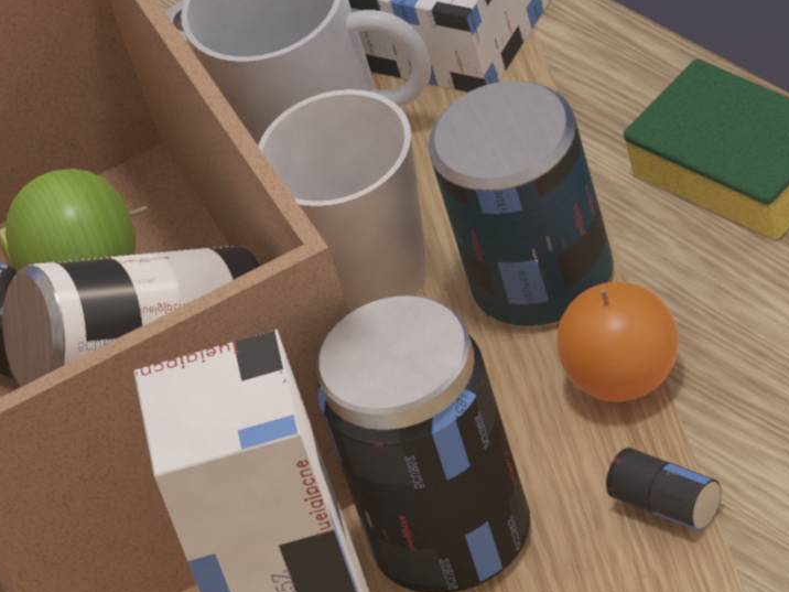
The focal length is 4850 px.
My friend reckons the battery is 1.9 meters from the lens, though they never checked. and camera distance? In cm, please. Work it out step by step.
Physical size ≈ 5.5 cm
Edge pixels: (610, 468), (717, 508)
Size in the image = √((717 − 610)² + (508 − 468)²) = 114 px
Depth = focal length × physical size / size in the image = 4850 × 5.5 / 114 = 234.0 cm
